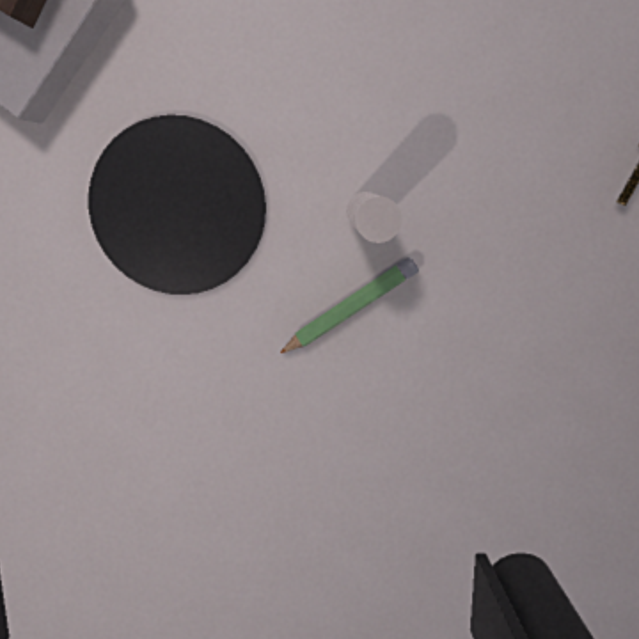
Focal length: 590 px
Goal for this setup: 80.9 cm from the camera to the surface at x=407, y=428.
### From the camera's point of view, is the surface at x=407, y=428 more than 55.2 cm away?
No

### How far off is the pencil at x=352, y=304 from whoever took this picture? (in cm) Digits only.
34

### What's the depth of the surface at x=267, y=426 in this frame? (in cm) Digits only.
36.9

